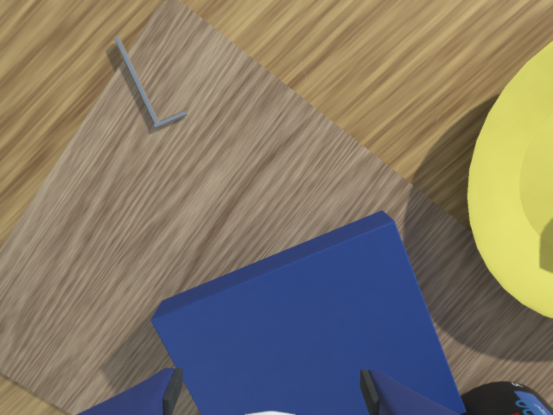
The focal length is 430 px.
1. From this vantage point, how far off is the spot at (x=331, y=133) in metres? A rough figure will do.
About 0.25 m.
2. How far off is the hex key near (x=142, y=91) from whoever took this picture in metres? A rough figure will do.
About 0.24 m.
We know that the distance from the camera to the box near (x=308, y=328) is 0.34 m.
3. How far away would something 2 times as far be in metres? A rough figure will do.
0.68 m.
